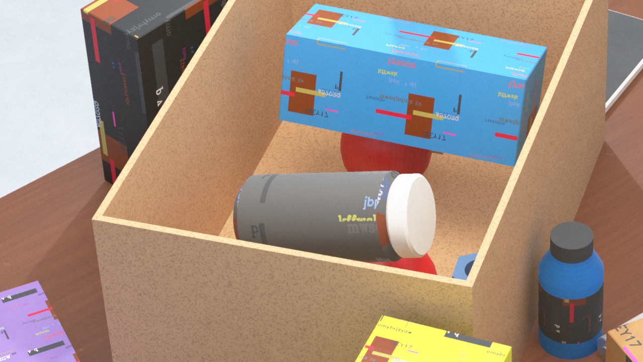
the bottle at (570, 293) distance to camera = 163 centimetres
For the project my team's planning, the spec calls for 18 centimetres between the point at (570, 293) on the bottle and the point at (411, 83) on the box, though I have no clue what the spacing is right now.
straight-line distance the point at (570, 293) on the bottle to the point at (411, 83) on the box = 19 centimetres
